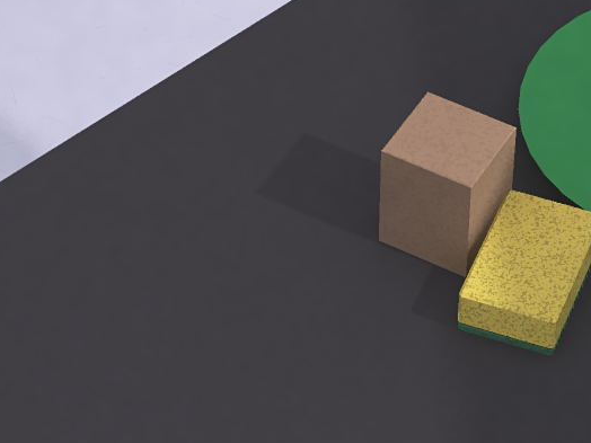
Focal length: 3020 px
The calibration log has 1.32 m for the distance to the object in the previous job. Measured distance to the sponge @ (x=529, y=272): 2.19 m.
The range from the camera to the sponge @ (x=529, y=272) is 2.19 m.
